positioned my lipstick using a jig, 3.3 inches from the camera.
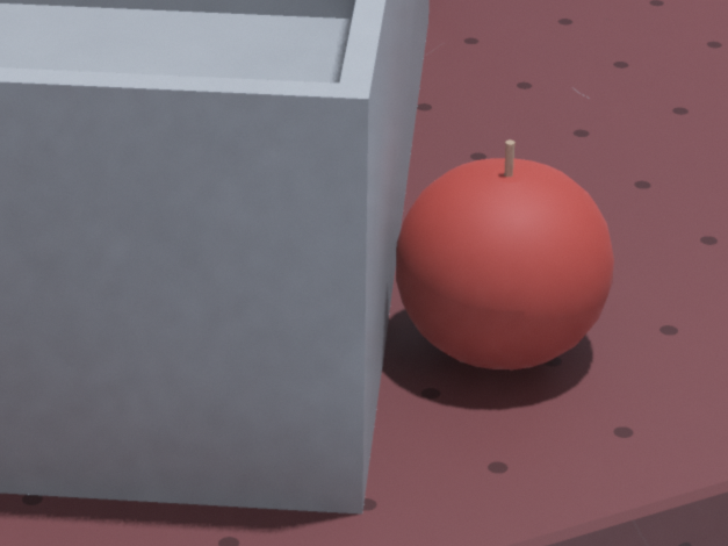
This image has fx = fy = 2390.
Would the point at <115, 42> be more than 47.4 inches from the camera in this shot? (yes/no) no
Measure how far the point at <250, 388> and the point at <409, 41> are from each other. 6.9 inches
